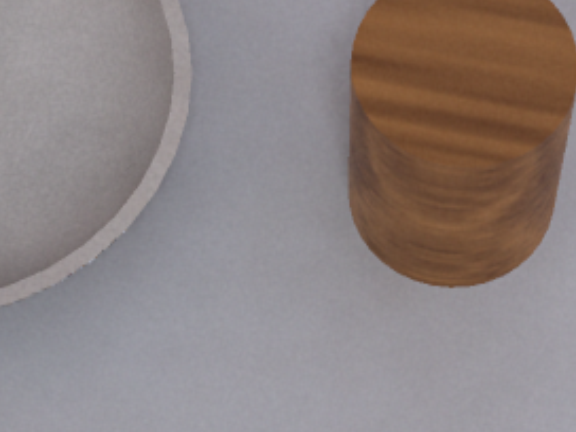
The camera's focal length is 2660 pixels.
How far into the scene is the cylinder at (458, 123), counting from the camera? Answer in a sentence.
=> The z-distance from the camera to the cylinder at (458, 123) is 419mm.
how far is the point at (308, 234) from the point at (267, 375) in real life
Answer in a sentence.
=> In the real scene, the point at (267, 375) and the point at (308, 234) are separated by 27mm, point to point.
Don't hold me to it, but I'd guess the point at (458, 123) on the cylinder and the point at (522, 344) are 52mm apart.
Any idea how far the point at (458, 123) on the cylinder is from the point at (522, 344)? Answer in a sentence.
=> The segment joining the point at (458, 123) on the cylinder and the point at (522, 344) has a length of 54mm.
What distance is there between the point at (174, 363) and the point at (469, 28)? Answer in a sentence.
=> The straight-line distance between the point at (174, 363) and the point at (469, 28) is 79mm.
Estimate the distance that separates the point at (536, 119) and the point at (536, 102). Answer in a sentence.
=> The Euclidean distance from the point at (536, 119) to the point at (536, 102) measures 3mm.
